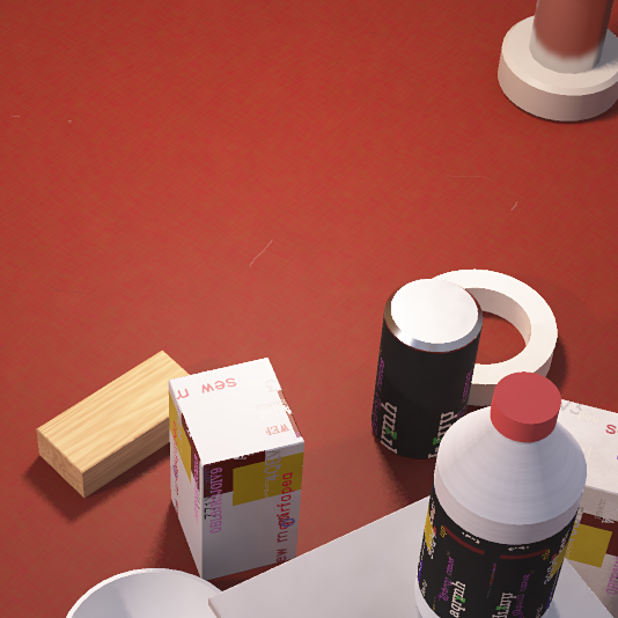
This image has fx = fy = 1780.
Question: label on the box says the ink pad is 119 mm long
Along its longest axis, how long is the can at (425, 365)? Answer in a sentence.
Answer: Along its longest axis, the can at (425, 365) measures 132 mm.

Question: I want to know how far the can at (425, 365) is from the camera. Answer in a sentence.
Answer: The can at (425, 365) is at a depth of 1178 mm.

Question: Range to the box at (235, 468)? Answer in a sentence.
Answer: Measured from the camera, the box at (235, 468) is 1104 mm away.

